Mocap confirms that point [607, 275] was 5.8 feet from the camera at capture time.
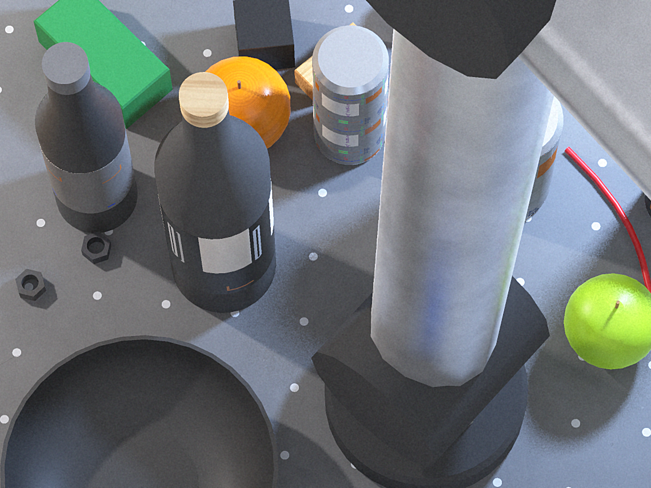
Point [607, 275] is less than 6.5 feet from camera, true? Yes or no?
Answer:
yes
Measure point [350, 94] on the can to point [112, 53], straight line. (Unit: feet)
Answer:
0.7 feet
